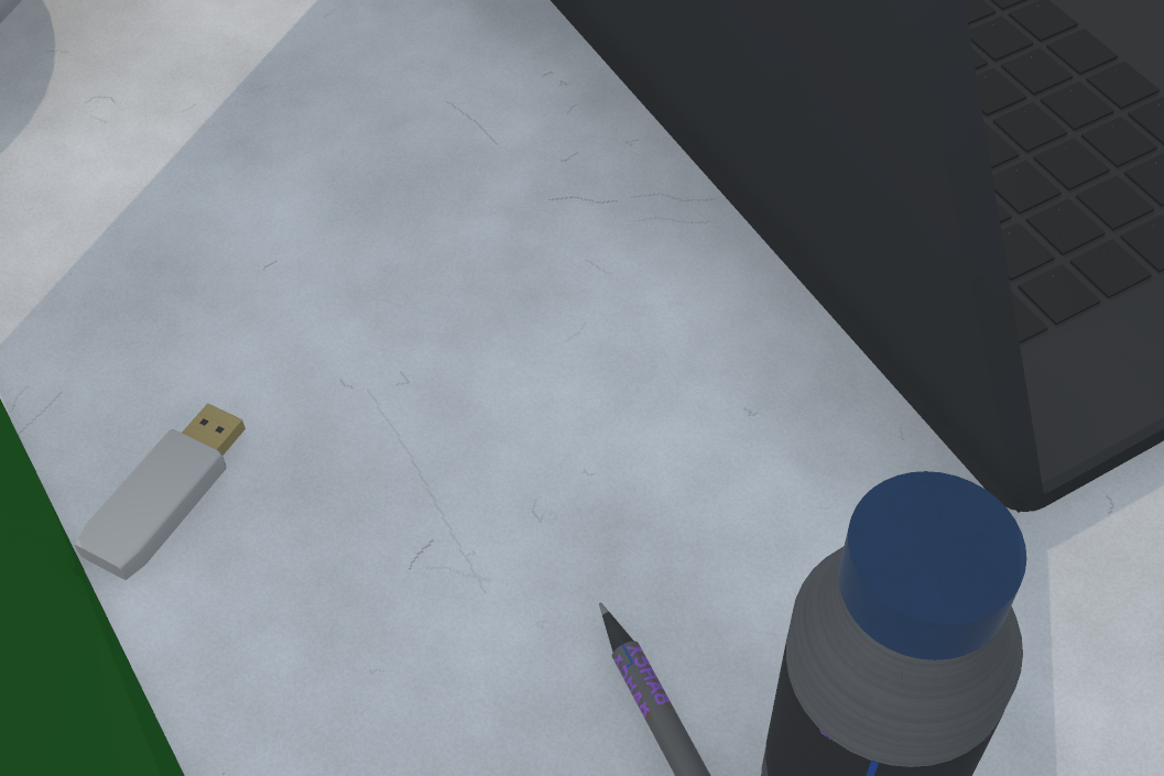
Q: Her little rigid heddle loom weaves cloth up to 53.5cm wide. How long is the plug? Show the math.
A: Distance from the camera ≈ 37.0 cm
Endpoints: (98, 565), (226, 413)
Size in pixels = √((226 - 98)² + (565 - 413)²) = 199 px
Focal length ≈ 1420 px
Real size = distance from the camera × size in pixels / focal length = 37.0 × 199 / 1420 = 5.2 cm
